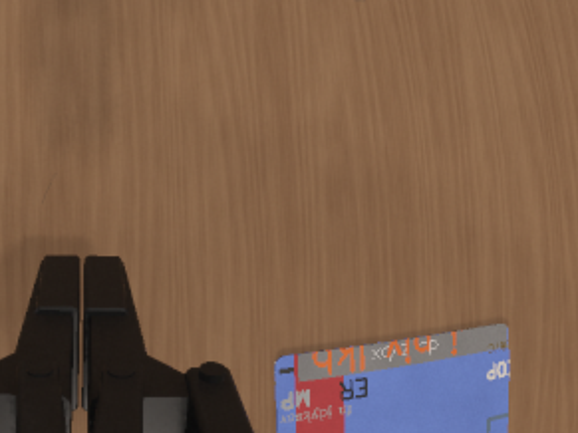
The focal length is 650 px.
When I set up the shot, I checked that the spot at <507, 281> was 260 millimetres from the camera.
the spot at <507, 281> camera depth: 260 millimetres
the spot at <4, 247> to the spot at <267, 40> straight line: 120 millimetres
